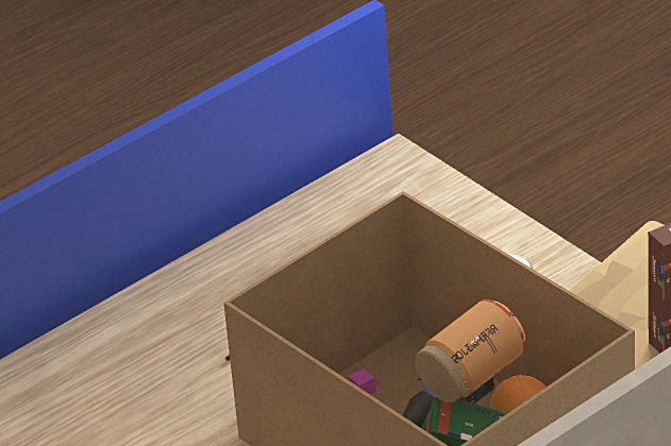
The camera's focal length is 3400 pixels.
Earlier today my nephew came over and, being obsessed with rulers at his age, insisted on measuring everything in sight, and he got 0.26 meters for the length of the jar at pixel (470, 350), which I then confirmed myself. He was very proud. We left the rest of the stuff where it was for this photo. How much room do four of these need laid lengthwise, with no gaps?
1.04 meters
